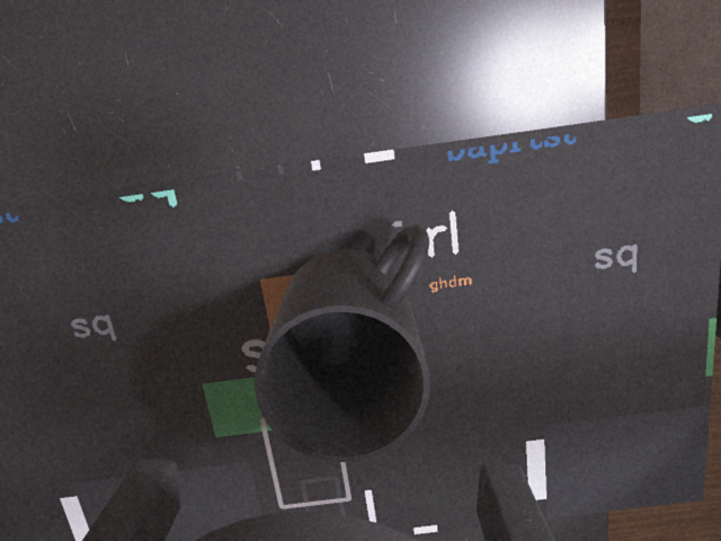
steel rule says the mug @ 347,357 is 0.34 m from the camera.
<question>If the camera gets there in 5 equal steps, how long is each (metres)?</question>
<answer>0.068 m.</answer>
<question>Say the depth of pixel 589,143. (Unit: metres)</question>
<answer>About 0.305 m.</answer>
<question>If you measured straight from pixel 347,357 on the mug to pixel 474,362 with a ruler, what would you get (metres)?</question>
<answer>About 0.086 m.</answer>
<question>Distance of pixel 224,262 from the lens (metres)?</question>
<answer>About 0.324 m.</answer>
